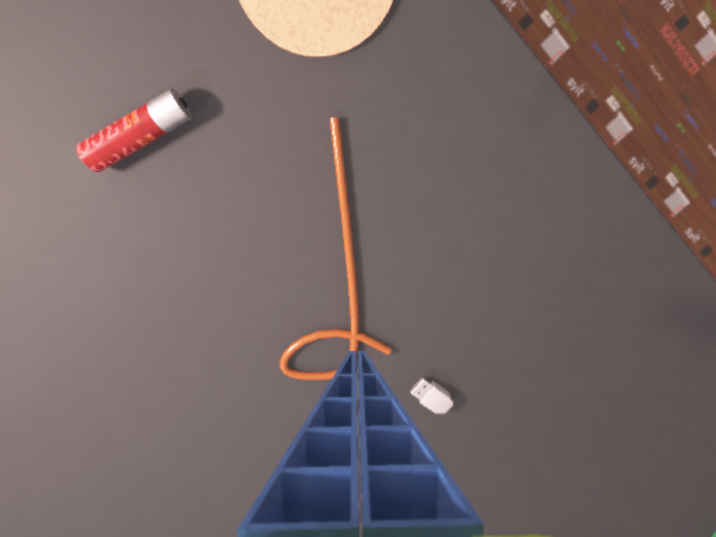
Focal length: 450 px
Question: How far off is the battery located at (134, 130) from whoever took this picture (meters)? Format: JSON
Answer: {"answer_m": 0.252}

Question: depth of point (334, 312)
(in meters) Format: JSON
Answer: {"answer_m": 0.307}

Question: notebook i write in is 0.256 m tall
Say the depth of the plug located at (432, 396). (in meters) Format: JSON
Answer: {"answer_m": 0.317}

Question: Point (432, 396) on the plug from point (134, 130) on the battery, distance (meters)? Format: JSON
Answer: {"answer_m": 0.251}

